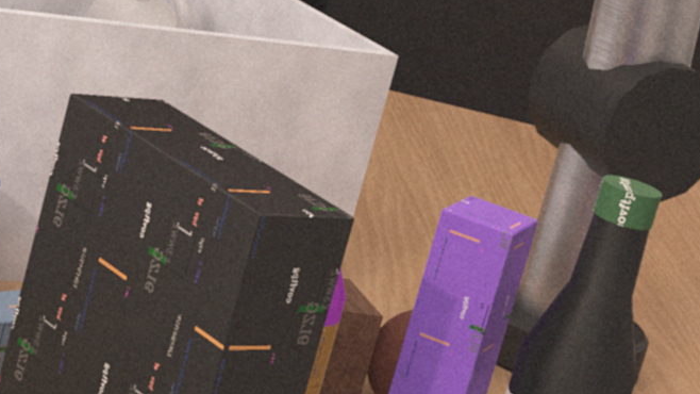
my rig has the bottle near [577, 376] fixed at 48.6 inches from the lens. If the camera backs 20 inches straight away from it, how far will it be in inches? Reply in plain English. Going by the figure you gave, it's 68.6 inches.
